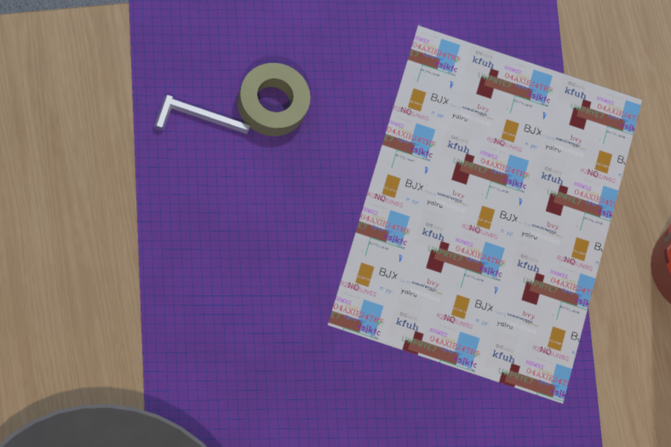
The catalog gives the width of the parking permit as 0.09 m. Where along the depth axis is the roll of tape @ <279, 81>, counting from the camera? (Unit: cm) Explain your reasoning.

Real size: about 6.1 cm
Opposite edges: (241, 83), (305, 115)
Size in pixels = sqrt((305 - 241)^2 + (115 - 83)^2) = 72 px
Focal length: about 2710 px
Distance = focal length * real size / size in pixels = 2710 * 6.1 / 72 = 229.6 cm
